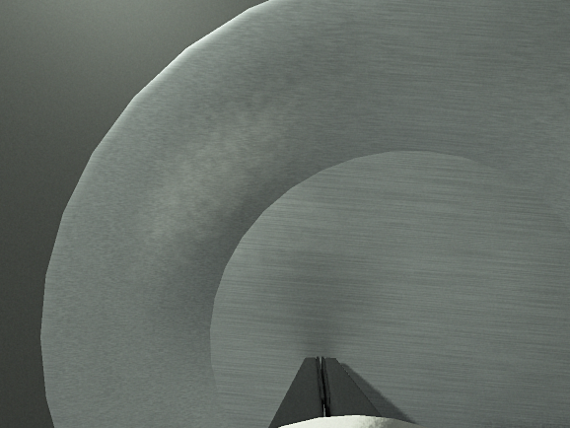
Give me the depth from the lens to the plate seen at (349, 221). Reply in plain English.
The plate seen at (349, 221) sits 137 mm from the camera.

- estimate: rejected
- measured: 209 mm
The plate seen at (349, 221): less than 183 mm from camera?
no

